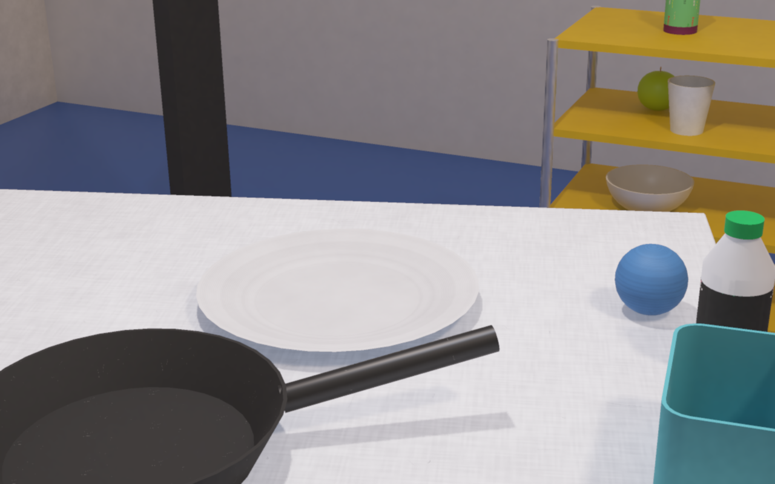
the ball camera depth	102.1 cm
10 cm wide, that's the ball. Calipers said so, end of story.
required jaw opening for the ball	10 cm
